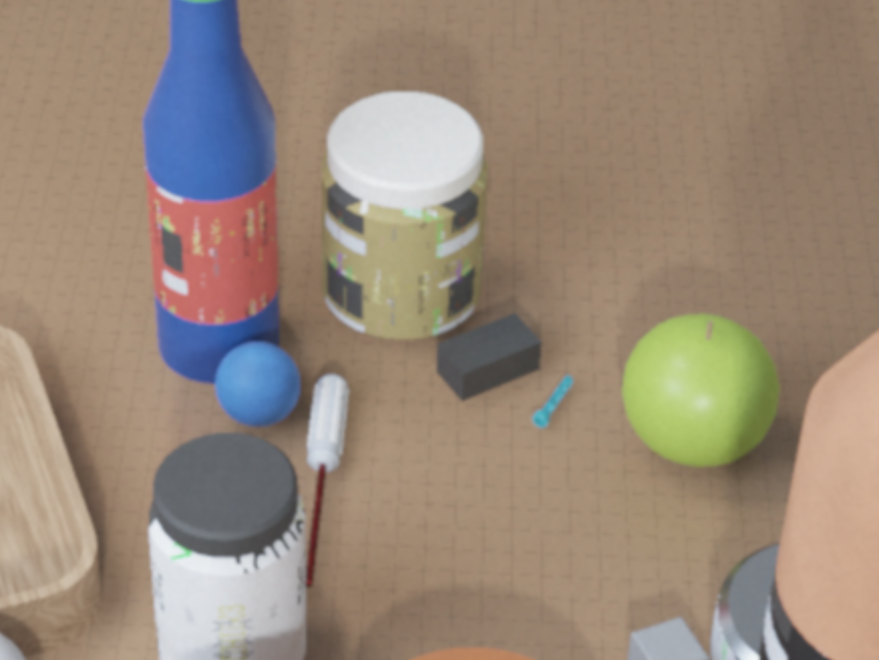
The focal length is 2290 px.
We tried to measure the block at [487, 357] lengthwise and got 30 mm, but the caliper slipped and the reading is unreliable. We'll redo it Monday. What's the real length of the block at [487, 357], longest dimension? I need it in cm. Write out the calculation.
Distance from the camera: about 109.8 cm
Opposite edges: (440, 376), (536, 338)
Apparent size = sqrt((536 - 440)^2 + (376 - 338)^2) = 103 px
Physical size = distance from the camera * apparent size / focal length = 109.8 * 103 / 2290 = 4.9 cm
